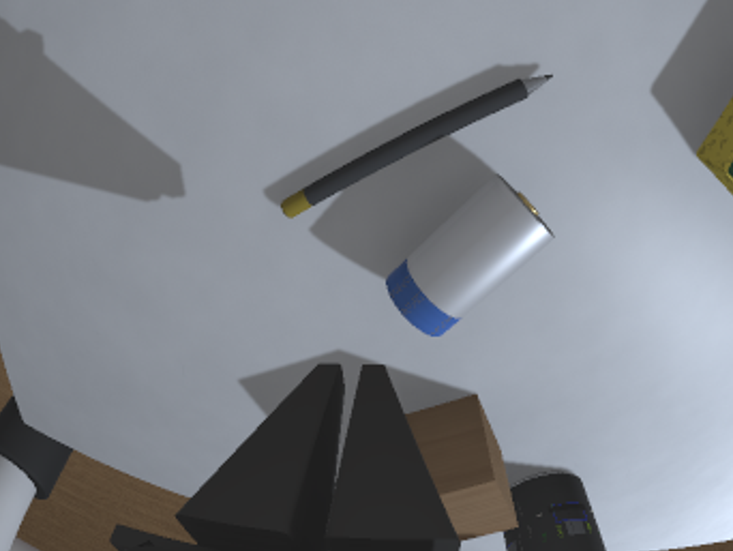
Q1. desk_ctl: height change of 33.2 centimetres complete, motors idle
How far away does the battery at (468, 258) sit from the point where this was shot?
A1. Approximately 14.9 centimetres.

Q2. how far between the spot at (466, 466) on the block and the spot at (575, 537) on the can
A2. Approximately 11 centimetres.

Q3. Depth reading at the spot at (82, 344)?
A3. Approximately 22.8 centimetres.

